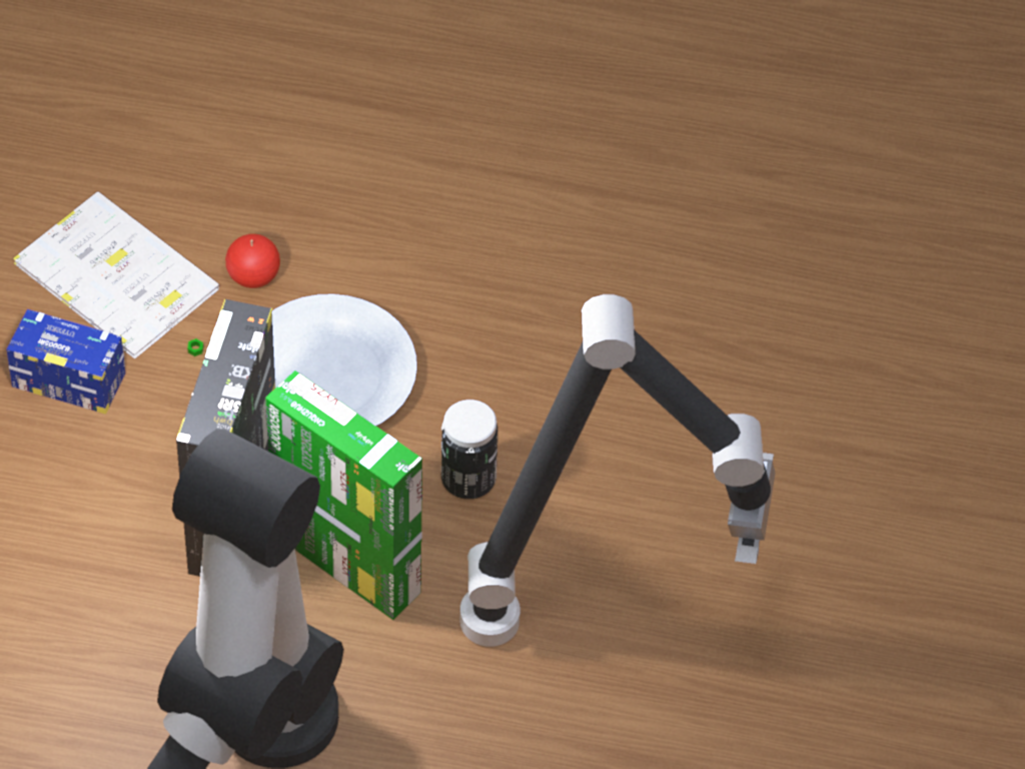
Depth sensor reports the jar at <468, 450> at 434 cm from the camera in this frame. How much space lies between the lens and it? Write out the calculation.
Distance: about 434.0 cm (as stated)
There's nothing to calculate: the depth is 434.0 cm.
